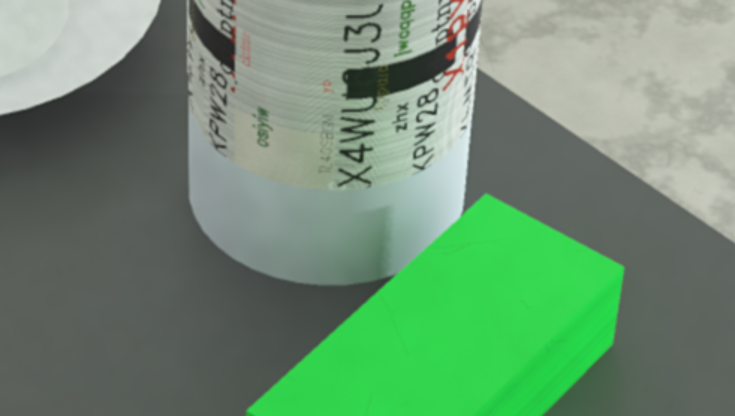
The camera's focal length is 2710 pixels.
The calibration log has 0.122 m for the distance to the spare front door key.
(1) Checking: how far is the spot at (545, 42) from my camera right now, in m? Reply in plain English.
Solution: 1.493 m.
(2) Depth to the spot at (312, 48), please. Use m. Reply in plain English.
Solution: I'd estimate 0.768 m.
